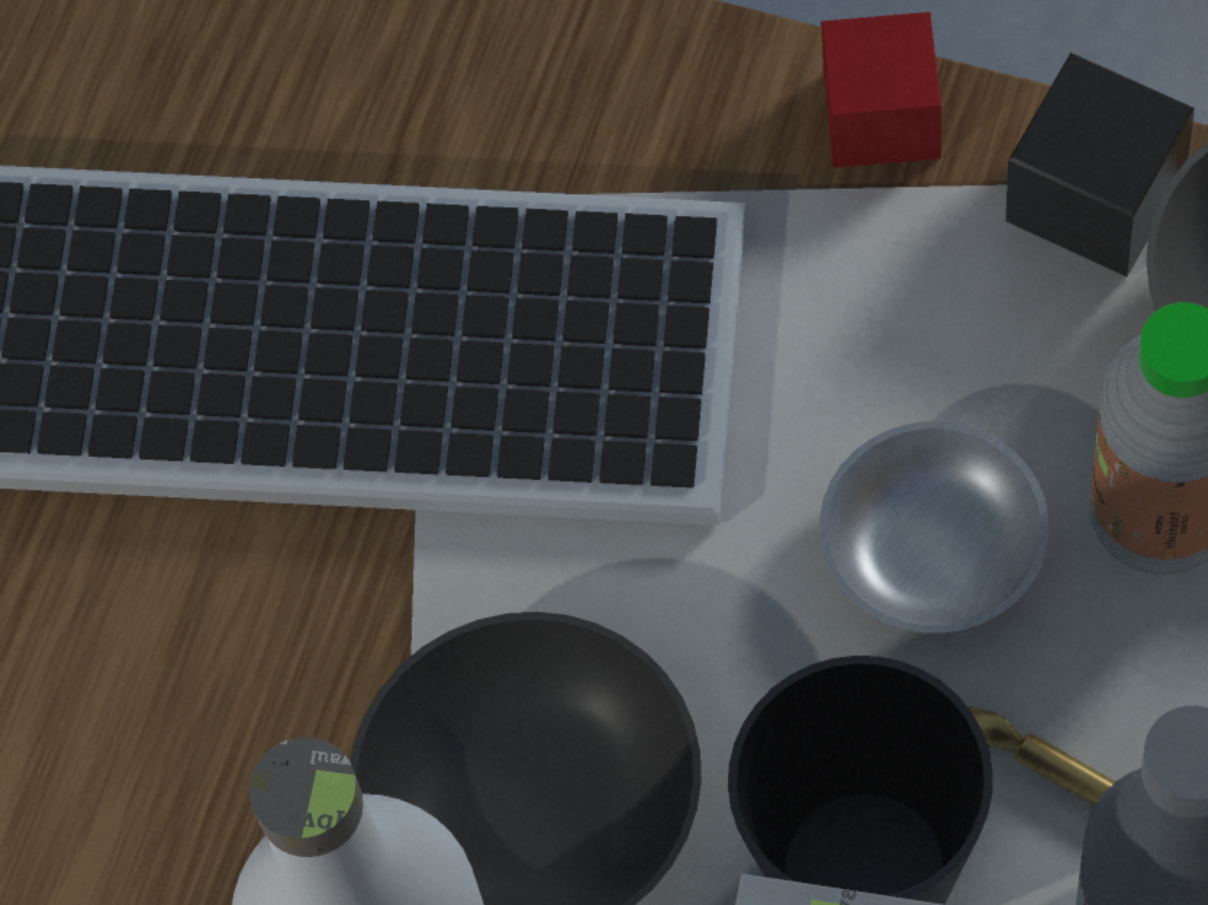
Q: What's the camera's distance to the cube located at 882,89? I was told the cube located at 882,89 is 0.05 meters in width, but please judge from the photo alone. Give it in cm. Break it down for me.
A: Actual size ≈ 4.3 cm
Opposite edges: (825, 94), (937, 84)
Size in pixels = √((937 − 825)² + (94 − 84)²) = 112 px
Focal length ≈ 4000 px
Distance from the camera = focal length × actual size / size in pixels = 4000 × 4.3 / 112 = 153.6 cm
